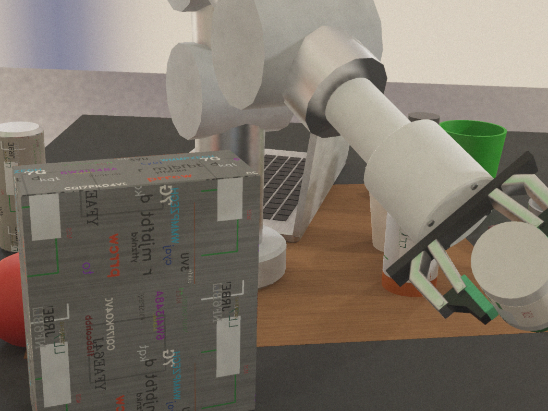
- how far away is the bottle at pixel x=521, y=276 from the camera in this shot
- 43.8 centimeters
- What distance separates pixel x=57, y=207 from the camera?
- 52.1 centimeters
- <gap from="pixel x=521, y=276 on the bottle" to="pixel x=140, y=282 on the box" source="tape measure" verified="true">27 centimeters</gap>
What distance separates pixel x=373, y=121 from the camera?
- 59 centimeters
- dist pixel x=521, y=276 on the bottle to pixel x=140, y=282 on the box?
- 27 centimeters
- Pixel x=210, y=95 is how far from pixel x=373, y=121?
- 25.7 centimeters
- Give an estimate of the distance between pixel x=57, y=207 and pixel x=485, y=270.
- 28.2 centimeters
